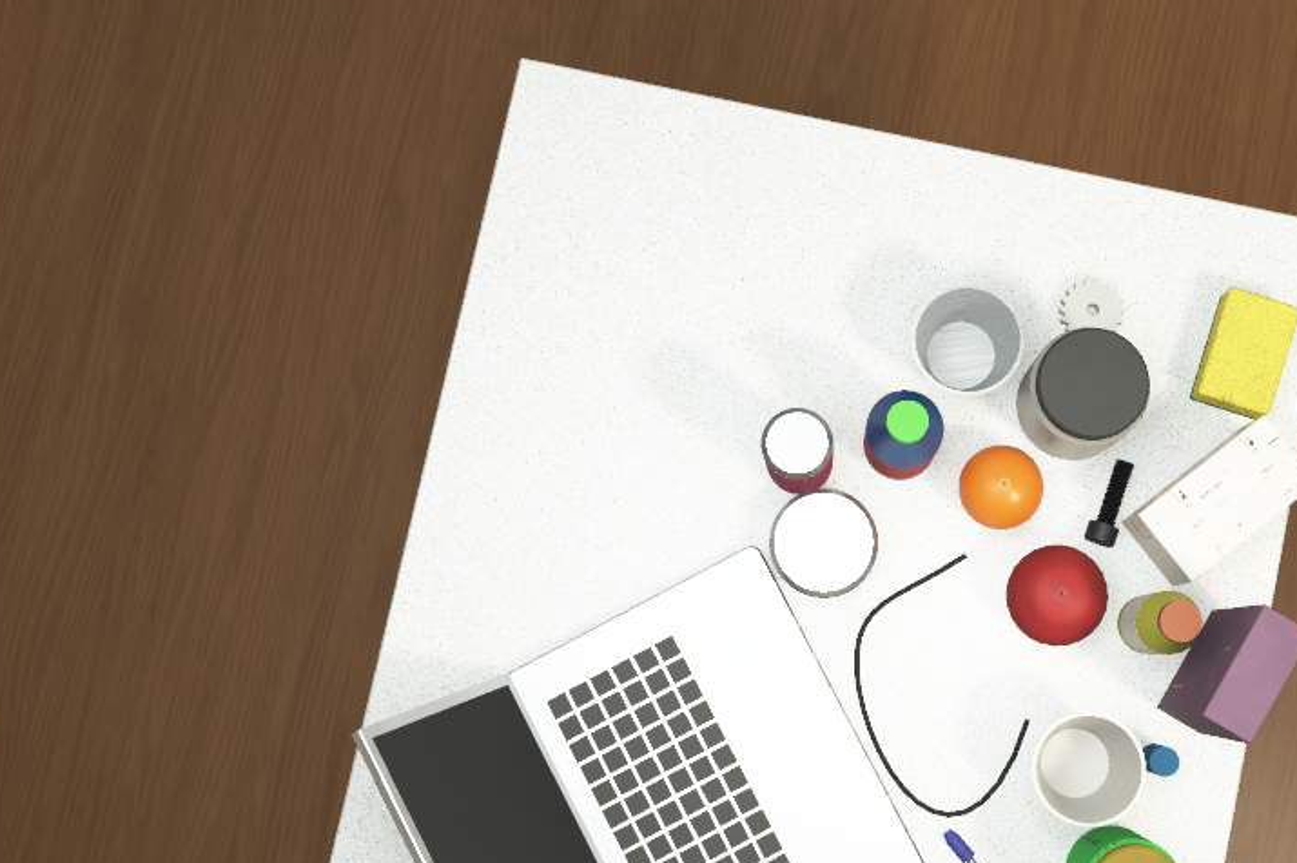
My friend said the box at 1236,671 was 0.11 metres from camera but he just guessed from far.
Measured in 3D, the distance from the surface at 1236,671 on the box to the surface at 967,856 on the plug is 0.28 metres.
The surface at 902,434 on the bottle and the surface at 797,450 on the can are 0.08 metres apart.
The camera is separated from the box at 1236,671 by 1.29 metres.
